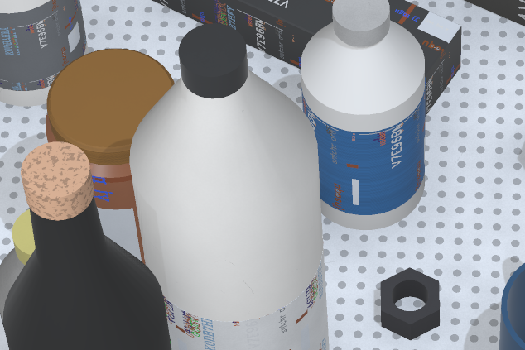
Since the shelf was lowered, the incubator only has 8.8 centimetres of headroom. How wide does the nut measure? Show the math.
Distance: about 142.2 cm
Edges: (381, 303), (439, 303)
Size in the image = 439 - 381 = 58 px
Focal length: about 2610 px
Physical size = distance * size in the image / focal length = 142.2 * 58 / 2610 = 3.2 cm
